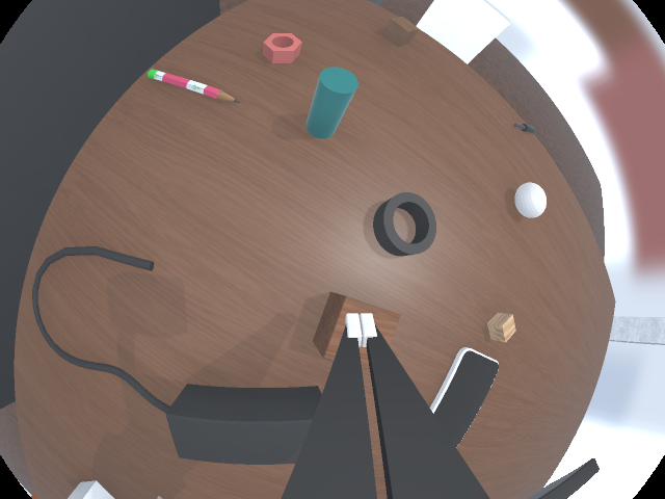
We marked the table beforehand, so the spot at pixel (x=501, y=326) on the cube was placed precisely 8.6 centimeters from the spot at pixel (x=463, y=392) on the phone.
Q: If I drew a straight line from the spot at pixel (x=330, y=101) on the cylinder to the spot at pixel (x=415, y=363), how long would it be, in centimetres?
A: 24.4 cm
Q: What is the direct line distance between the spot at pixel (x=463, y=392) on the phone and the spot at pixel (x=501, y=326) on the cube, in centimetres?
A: 8.6 cm
